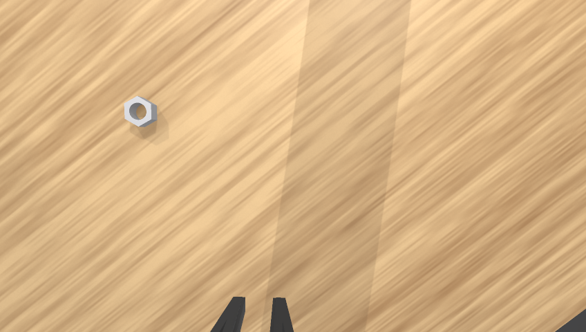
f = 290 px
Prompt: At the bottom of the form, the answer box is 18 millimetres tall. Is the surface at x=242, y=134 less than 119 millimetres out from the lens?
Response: No.

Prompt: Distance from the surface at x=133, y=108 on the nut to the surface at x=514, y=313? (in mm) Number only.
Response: 298

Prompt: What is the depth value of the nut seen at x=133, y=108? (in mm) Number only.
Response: 178

